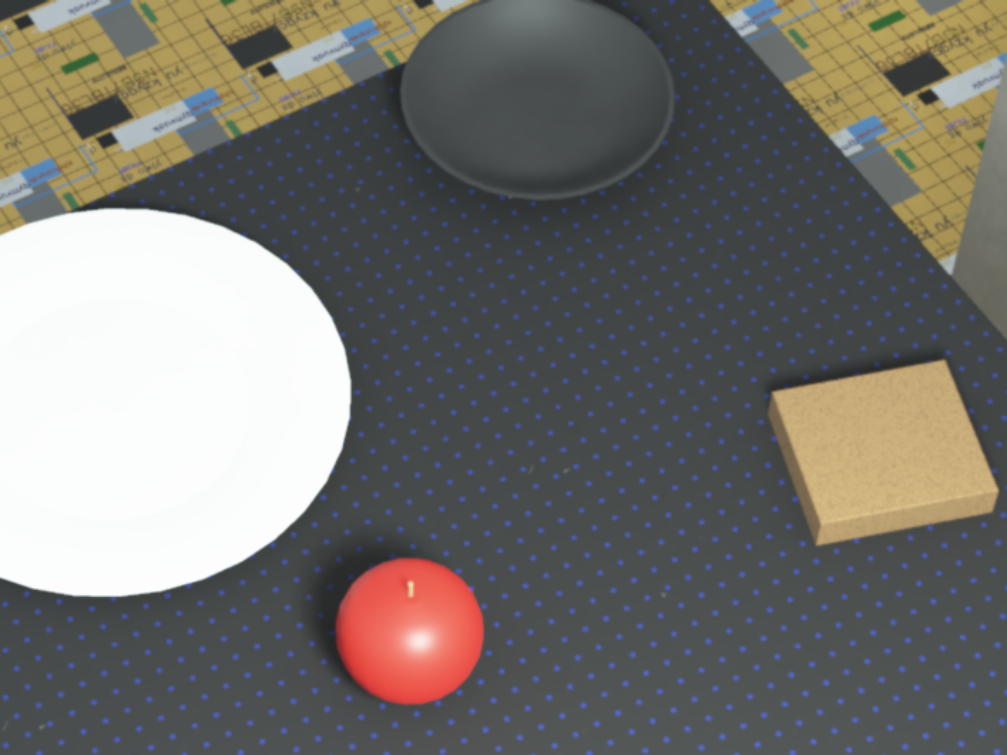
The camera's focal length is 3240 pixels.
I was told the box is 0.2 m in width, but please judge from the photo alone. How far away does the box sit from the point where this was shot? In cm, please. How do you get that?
Real size ≈ 10.0 cm
Edges: (787, 469), (975, 434)
Size in pixels = sqrt((975 - 787)^2 + (469 - 434)^2) = 191 px
Distance from the camera = focal length * real size / size in pixels = 3240 * 10.0 / 191 = 169.6 cm
